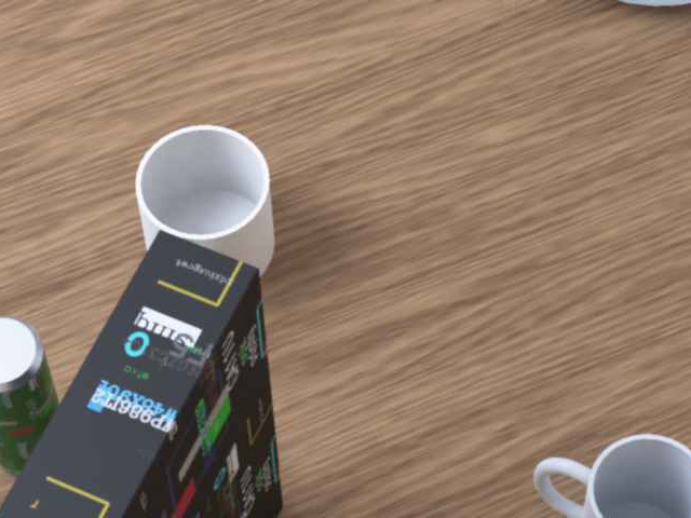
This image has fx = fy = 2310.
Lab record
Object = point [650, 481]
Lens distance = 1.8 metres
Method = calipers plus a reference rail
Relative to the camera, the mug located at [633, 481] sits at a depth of 1.8 metres.
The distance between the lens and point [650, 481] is 1.8 metres.
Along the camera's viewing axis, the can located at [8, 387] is 1.72 metres out.
